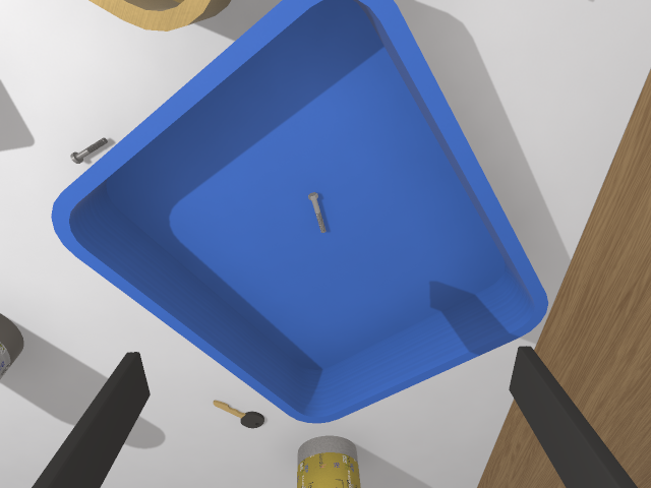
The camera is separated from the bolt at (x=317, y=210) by 0.216m.
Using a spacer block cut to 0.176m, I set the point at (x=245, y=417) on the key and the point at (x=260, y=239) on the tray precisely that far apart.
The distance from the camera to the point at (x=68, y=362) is 0.284m.
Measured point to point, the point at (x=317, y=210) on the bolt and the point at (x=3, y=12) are 0.162m apart.
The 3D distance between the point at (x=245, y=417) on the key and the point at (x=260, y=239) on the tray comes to 0.176m.
